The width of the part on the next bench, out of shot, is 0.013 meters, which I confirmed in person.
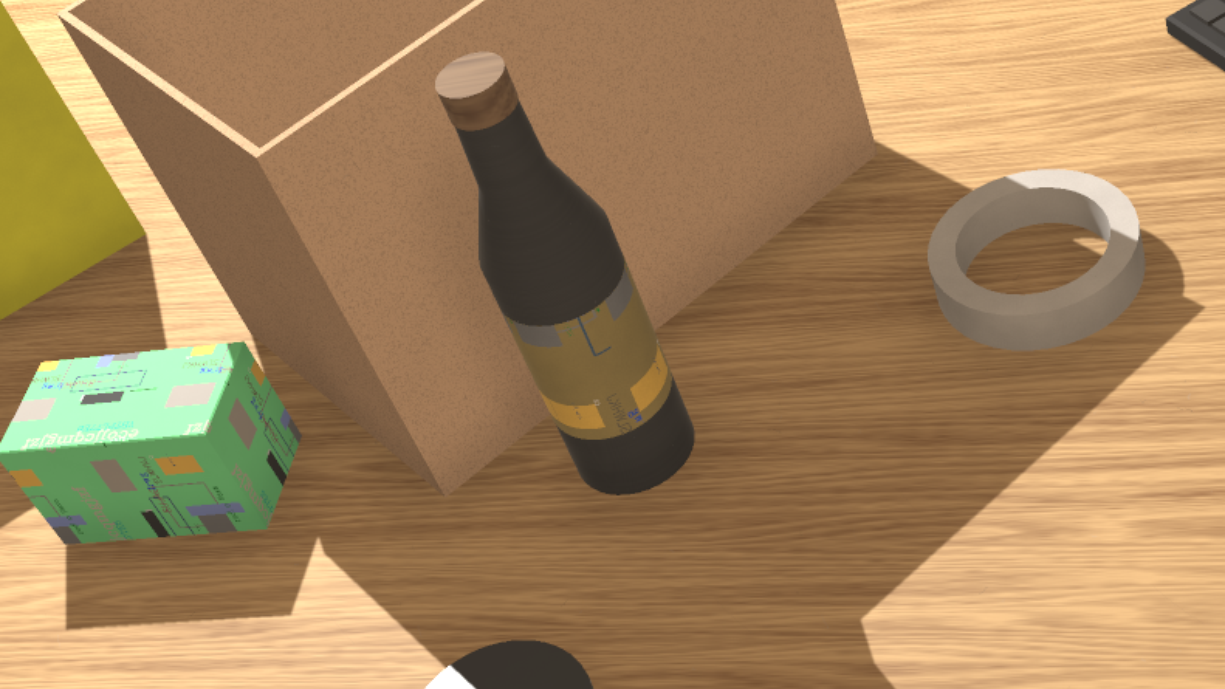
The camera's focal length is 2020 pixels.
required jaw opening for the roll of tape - 0.101 meters
